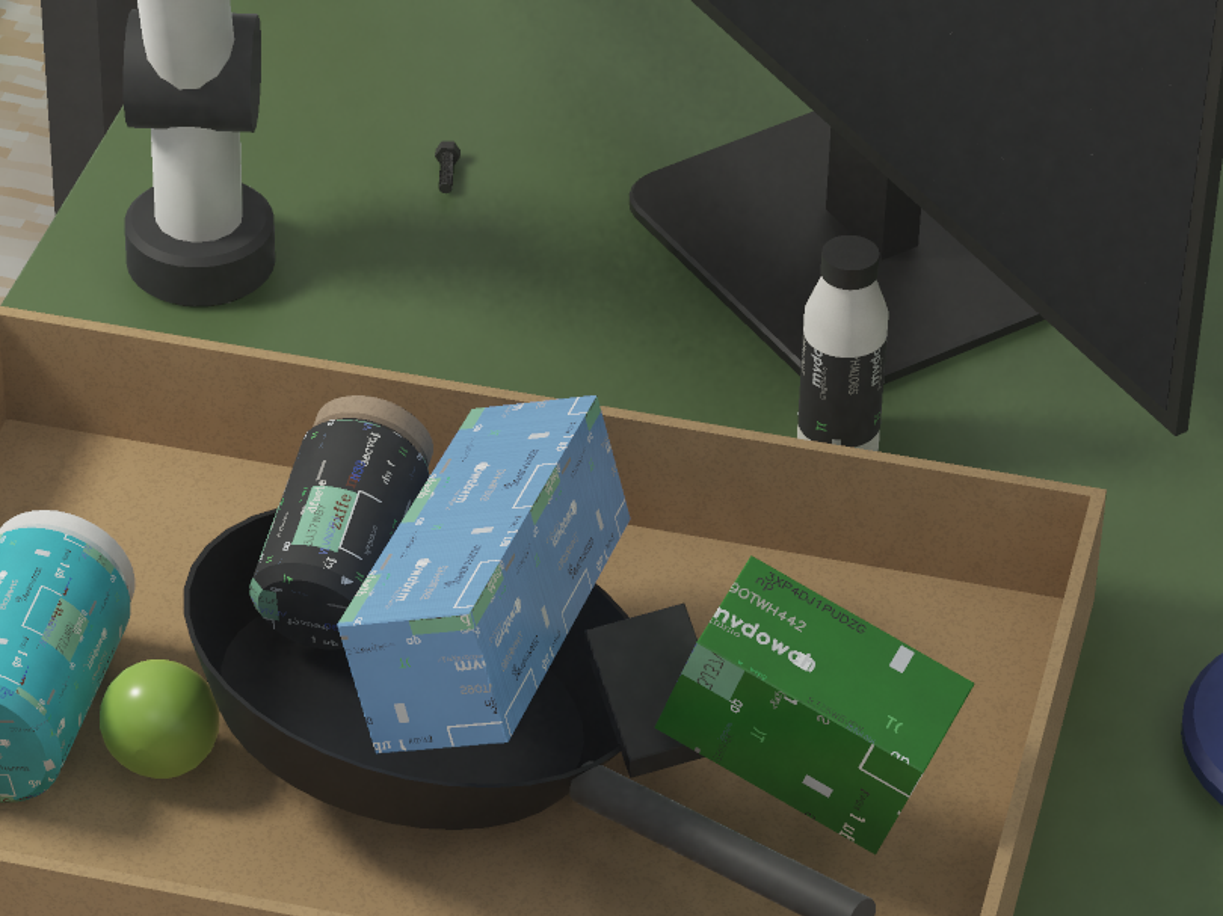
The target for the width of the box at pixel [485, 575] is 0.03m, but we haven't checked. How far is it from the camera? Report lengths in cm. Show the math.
Actual size ≈ 9.9 cm
Endpoints: (398, 525), (573, 621)
Size in the image = √((573 - 398)² + (621 - 525)²) = 200 px
Focal length ≈ 5150 px
Depth = focal length · actual size / size in the image = 5150 · 9.9 / 200 = 254.9 cm
